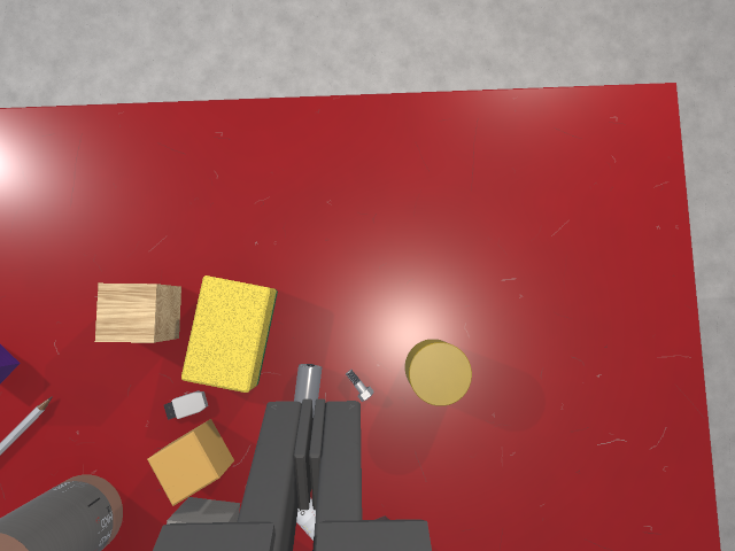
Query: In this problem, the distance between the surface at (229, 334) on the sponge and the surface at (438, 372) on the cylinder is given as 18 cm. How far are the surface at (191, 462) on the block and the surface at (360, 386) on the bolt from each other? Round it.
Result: Around 15 cm.
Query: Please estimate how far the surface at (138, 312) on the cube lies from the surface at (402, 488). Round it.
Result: Around 28 cm.
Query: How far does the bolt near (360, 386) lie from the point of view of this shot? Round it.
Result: Around 39 cm.
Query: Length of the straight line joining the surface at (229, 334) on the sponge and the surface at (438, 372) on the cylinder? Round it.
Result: 18 cm.
